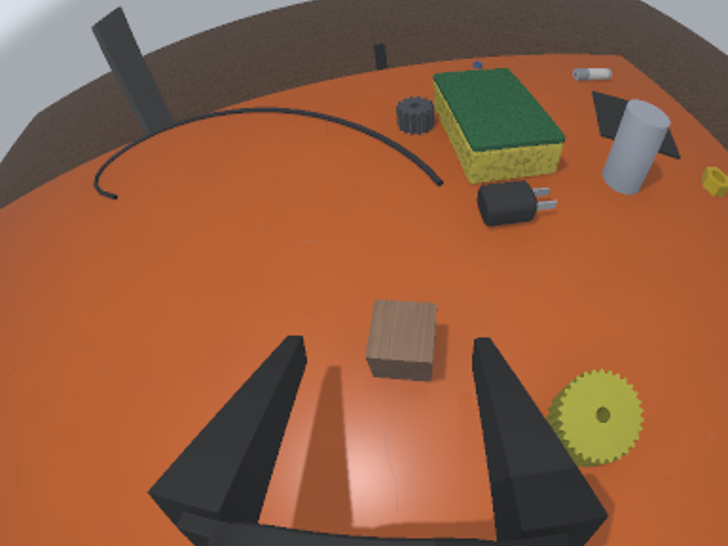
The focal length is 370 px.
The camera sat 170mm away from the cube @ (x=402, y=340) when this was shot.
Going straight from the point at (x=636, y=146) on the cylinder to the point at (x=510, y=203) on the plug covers 108mm.
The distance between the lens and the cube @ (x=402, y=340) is 170mm.
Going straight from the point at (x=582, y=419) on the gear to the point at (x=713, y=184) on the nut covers 260mm.
